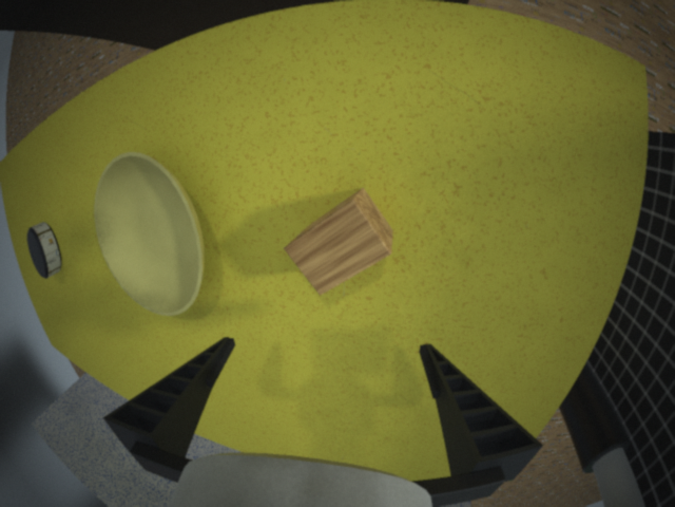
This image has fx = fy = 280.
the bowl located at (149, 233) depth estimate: 21 centimeters
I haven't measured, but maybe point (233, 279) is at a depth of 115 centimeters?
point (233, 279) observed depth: 22 centimeters
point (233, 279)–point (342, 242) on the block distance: 12 centimeters
